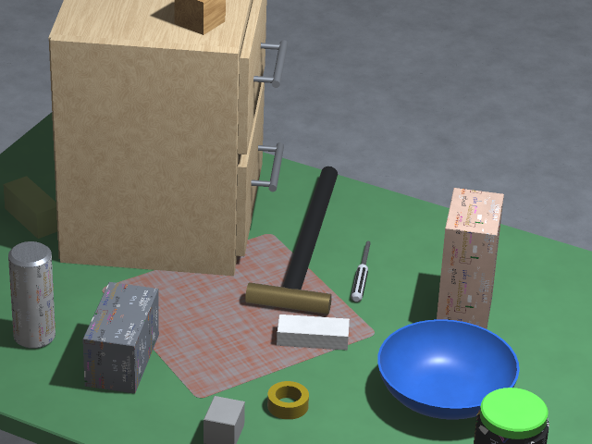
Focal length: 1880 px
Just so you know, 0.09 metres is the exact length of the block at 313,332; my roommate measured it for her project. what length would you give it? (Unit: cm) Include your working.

Physical size: about 9.0 cm (your figure)
Answer: 9.0 cm
